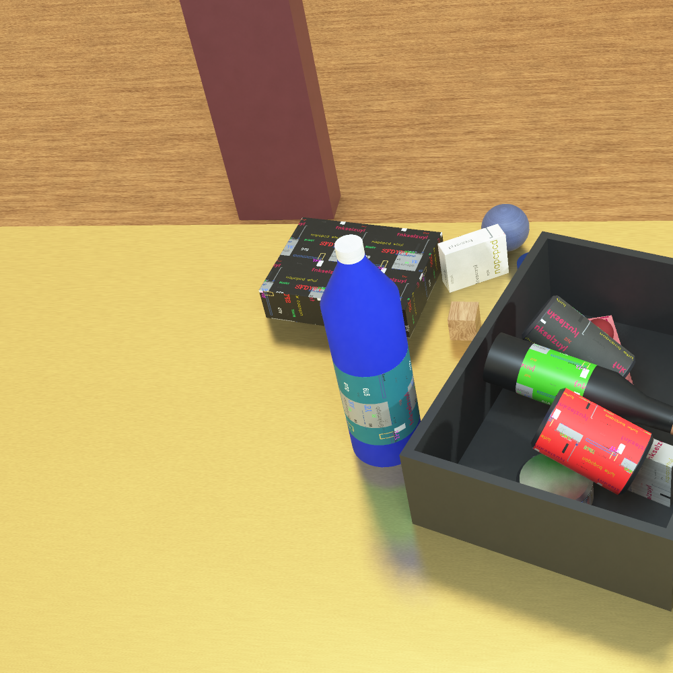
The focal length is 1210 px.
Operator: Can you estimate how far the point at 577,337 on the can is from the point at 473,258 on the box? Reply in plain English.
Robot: Roughly 0.28 metres in a straight line.
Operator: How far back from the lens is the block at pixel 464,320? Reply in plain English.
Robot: Estimated at 1.57 metres.
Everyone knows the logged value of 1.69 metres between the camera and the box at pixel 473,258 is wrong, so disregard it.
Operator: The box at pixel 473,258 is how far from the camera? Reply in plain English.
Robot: 1.64 metres, roughly.
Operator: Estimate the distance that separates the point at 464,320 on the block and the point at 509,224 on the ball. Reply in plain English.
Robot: It's about 0.18 metres.
